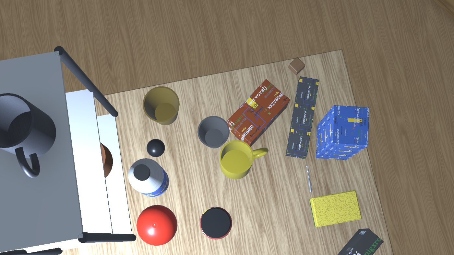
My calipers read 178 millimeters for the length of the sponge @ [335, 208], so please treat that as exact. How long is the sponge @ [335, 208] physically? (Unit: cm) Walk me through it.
Actual span = 17.8 cm (your figure)
Answer: 17.8 cm
